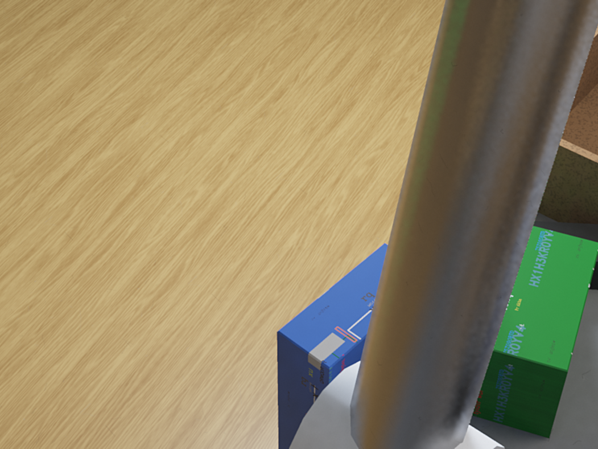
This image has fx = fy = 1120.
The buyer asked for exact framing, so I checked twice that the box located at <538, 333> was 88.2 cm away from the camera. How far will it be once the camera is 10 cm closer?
78.2 cm

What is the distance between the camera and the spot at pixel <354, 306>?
73.6 cm

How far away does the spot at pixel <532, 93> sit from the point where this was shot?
47.1 cm

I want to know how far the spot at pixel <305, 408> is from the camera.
75 cm

